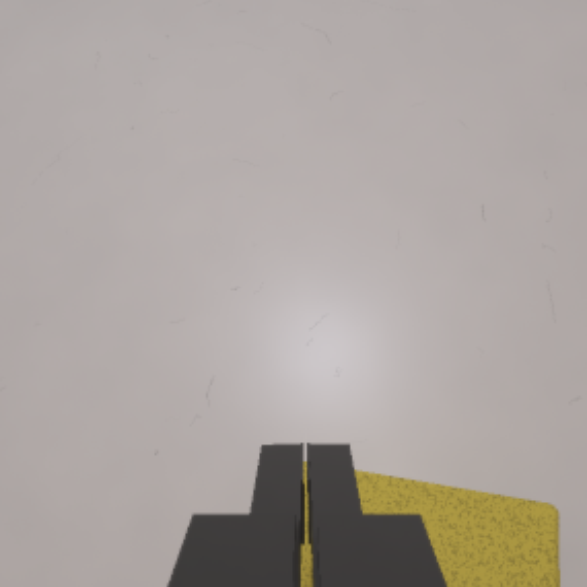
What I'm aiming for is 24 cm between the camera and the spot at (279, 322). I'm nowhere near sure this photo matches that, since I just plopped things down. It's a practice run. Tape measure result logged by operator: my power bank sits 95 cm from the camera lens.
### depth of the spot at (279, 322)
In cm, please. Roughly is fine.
26 cm.

